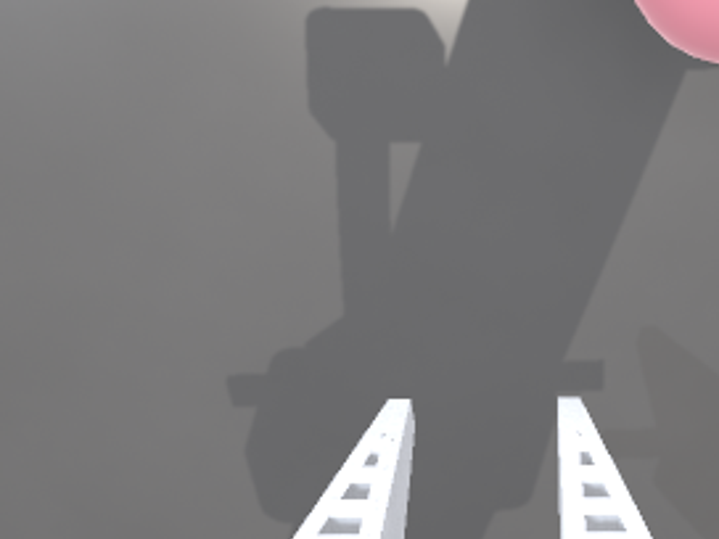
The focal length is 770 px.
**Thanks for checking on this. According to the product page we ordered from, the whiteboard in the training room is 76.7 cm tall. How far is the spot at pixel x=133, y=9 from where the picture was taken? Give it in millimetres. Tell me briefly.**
It's about 242 mm away.

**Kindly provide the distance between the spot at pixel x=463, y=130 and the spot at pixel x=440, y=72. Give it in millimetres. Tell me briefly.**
19 mm

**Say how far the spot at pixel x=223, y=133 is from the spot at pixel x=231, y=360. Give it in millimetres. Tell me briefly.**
approx 78 mm

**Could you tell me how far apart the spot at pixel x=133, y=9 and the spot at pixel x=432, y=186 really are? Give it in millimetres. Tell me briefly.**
Just about 97 mm.

